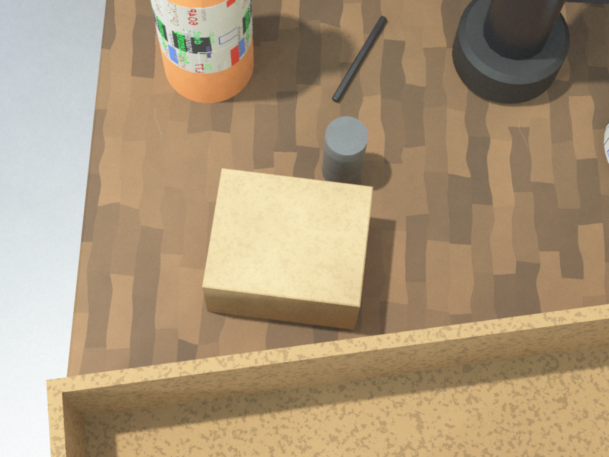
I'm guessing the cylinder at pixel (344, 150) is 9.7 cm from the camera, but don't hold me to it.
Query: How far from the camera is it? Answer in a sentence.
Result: I'd say 64.2 cm.
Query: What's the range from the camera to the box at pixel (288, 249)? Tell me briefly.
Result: 62 cm, roughly.
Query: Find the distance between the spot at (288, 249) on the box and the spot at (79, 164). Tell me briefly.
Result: About 106.3 cm, straight-line.
